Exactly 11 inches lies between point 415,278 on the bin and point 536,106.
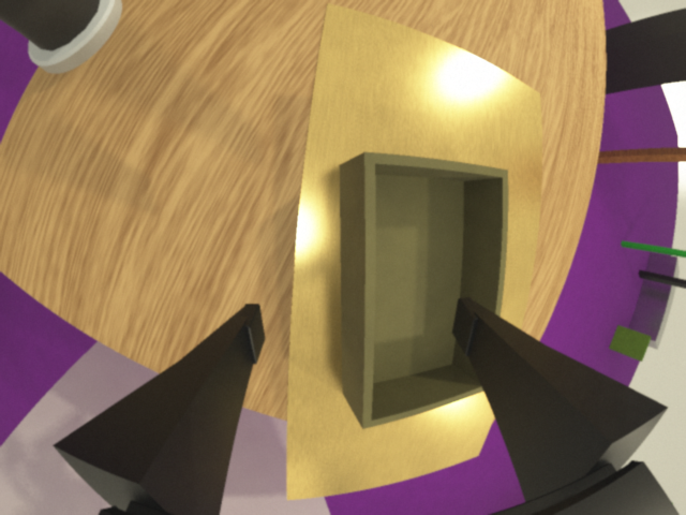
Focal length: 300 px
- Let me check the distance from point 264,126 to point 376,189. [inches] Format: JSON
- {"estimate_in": 4}
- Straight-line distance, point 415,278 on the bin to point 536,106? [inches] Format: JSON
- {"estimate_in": 11}
